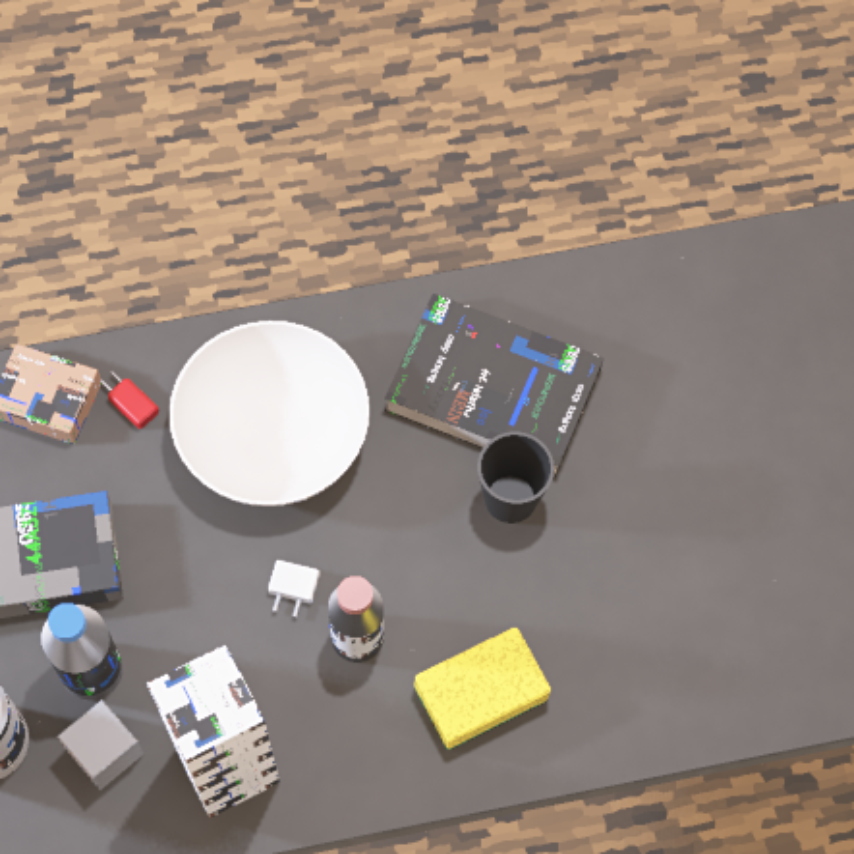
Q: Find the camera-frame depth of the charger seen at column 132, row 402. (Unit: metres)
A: Maybe 1.84 meters.
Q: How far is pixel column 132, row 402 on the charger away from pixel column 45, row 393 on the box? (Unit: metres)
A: Just about 0.08 meters.
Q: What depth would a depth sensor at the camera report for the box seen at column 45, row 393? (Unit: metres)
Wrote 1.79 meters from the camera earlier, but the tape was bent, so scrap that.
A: About 1.83 meters from the camera.
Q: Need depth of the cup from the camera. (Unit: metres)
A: I'd say 1.83 meters.
